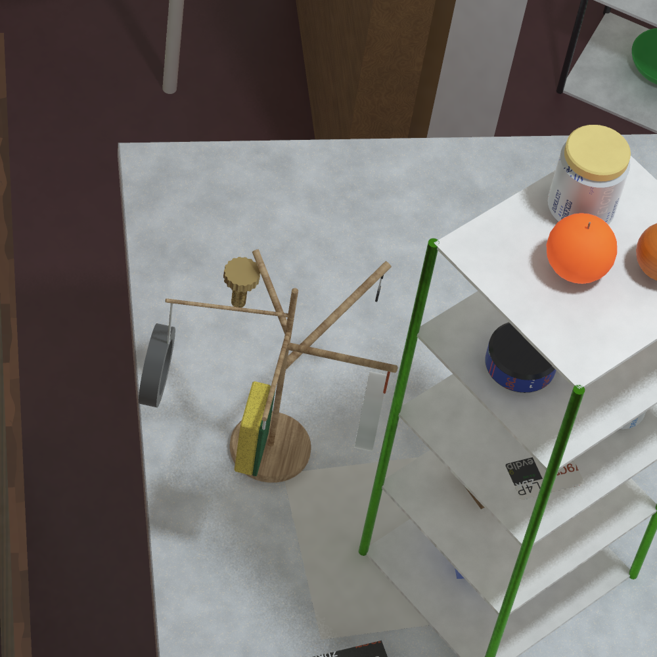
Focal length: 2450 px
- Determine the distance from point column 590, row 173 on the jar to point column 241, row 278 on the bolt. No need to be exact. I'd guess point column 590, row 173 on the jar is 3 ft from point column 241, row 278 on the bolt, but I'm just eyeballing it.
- roughly 2 ft
